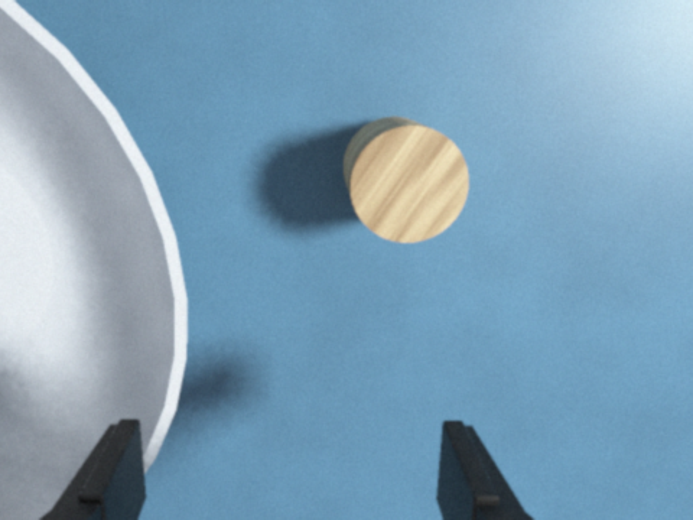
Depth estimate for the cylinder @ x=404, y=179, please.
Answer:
15.3 cm
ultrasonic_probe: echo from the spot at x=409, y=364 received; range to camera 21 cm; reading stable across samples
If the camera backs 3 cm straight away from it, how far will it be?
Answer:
24 cm
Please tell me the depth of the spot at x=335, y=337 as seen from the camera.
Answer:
20.5 cm
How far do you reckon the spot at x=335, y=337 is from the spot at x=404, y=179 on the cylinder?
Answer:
7.1 cm
